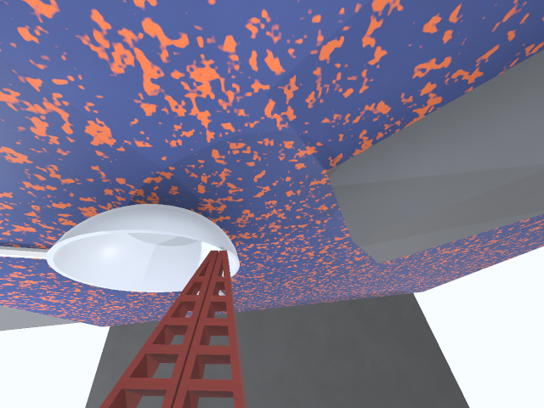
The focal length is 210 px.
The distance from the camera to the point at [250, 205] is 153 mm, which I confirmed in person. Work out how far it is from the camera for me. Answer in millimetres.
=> 153 mm.
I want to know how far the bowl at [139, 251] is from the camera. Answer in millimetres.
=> 172 mm.
